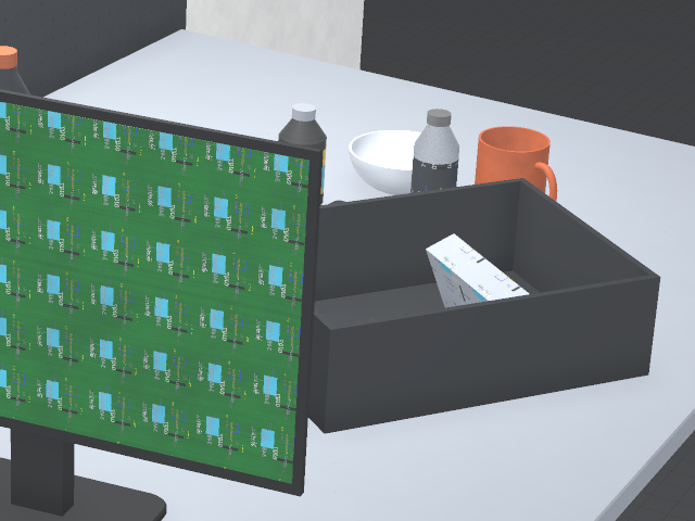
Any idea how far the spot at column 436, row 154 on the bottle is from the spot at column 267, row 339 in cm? roughly 89 cm
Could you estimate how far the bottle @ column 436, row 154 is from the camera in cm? roughly 295 cm
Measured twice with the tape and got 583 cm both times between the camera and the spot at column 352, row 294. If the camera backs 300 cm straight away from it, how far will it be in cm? 883 cm
